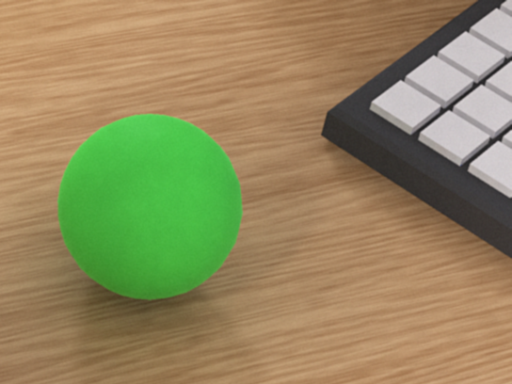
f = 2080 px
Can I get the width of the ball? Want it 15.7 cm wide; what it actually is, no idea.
Roughly 5.2 cm.
